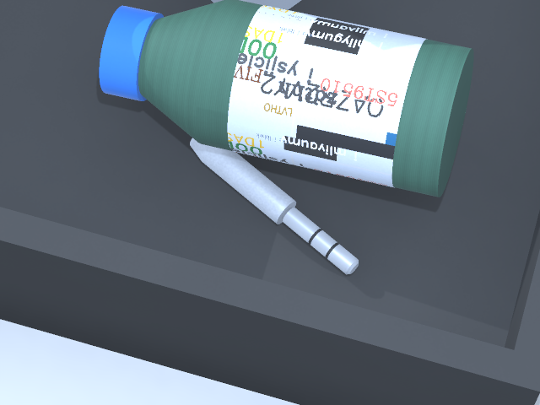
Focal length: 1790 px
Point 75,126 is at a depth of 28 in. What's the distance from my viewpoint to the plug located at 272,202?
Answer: 27 in
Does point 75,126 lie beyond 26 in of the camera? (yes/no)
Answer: yes
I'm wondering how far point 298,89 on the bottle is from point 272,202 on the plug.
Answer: 2 in
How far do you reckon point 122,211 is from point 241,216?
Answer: 2 in
